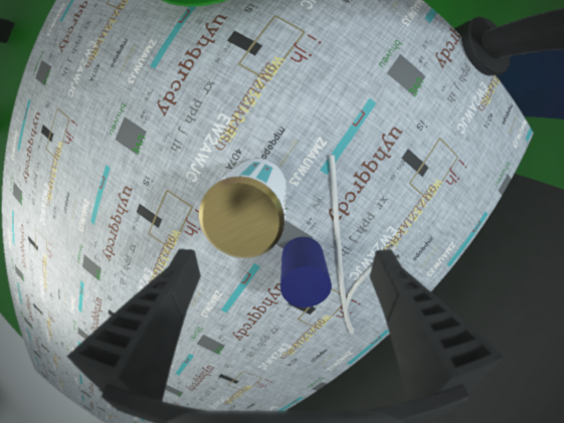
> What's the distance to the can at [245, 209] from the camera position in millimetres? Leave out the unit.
178
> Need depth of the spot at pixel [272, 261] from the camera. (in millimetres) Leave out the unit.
329
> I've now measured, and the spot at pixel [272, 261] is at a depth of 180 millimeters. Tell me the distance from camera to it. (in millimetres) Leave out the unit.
180
